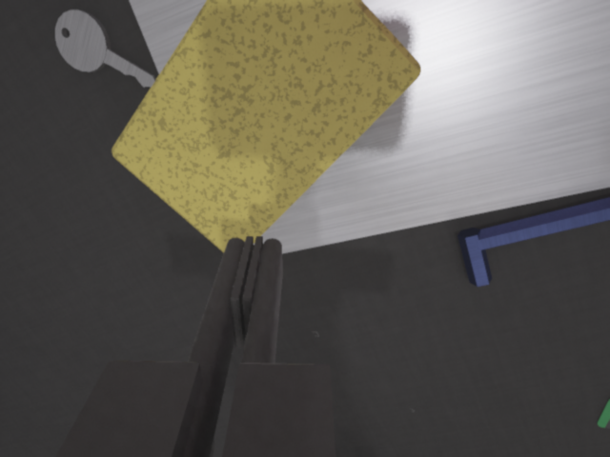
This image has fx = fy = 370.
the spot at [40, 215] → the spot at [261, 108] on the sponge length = 152 millimetres
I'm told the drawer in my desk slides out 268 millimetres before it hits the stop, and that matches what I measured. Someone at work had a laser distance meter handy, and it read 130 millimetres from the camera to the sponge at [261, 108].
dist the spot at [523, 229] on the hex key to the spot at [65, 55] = 205 millimetres
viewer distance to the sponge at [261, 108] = 130 millimetres
